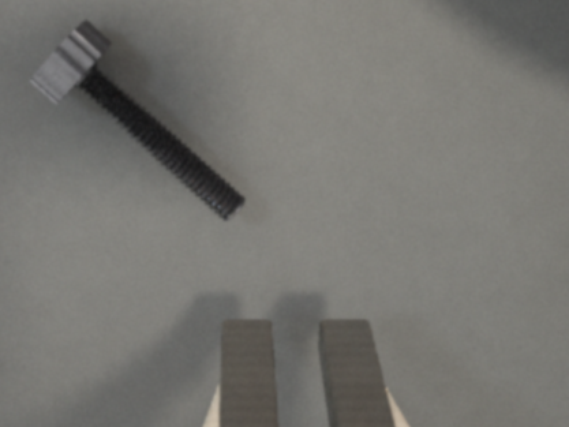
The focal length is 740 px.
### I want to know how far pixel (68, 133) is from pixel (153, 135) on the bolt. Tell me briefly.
19 mm

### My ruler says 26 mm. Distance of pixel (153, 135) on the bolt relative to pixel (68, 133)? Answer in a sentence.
I get 26 mm.

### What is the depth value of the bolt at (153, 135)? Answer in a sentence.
The camera is 173 mm from the bolt at (153, 135).

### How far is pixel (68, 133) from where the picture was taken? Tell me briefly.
184 mm.

